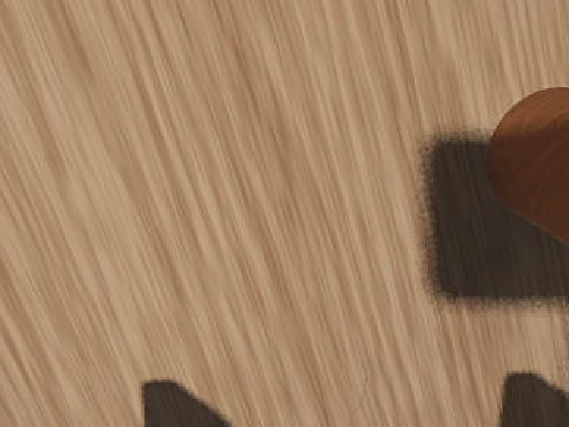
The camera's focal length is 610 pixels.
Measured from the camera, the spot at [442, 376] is 16 cm away.
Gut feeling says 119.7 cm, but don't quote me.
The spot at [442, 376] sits 16 cm from the camera.
